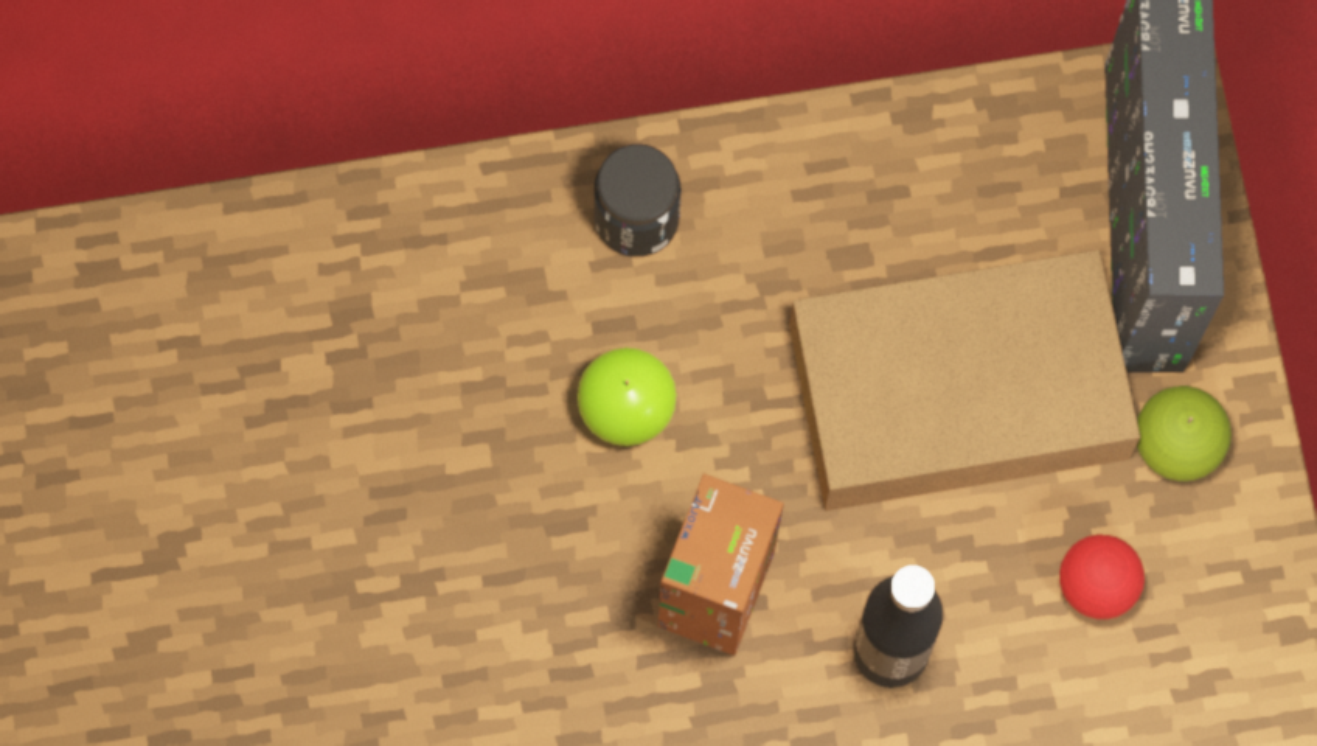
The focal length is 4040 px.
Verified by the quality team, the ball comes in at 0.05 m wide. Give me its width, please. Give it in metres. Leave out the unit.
0.05
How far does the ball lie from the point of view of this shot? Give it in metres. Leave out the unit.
2.41
